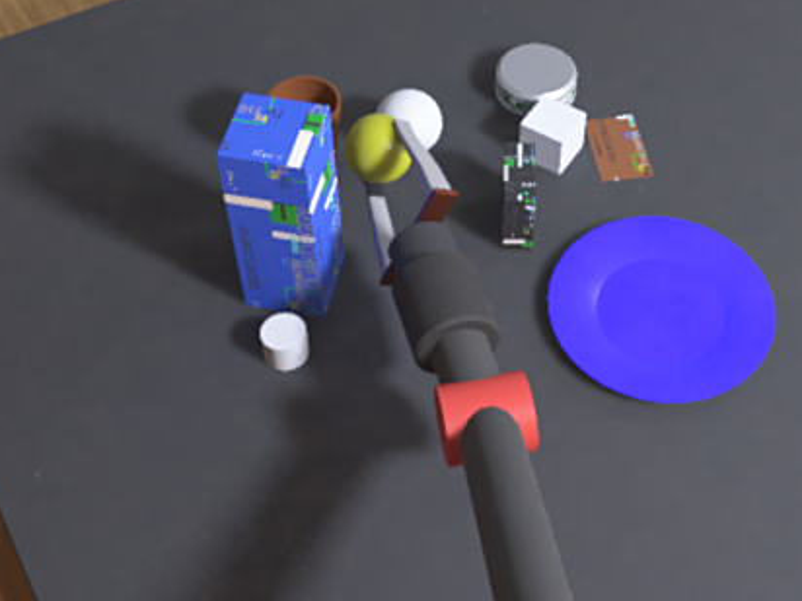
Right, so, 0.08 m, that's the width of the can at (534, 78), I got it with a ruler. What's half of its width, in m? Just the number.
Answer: 0.04
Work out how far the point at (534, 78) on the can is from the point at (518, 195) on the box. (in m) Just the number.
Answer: 0.2
